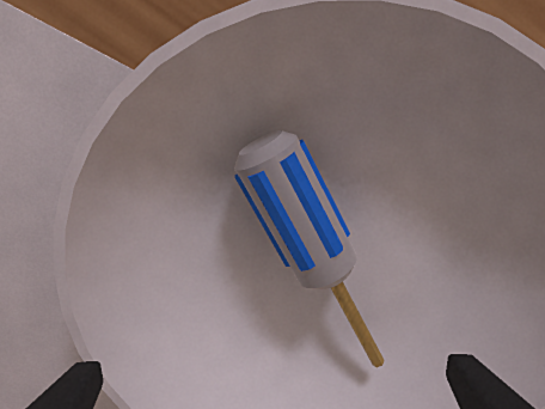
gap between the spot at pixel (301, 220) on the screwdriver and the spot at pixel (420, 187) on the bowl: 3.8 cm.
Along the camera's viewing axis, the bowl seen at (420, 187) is 13.1 cm out.
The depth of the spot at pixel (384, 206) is 13.4 cm.
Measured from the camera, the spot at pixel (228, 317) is 14.8 cm away.
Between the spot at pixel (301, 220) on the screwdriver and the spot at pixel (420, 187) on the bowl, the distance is 3.8 cm.
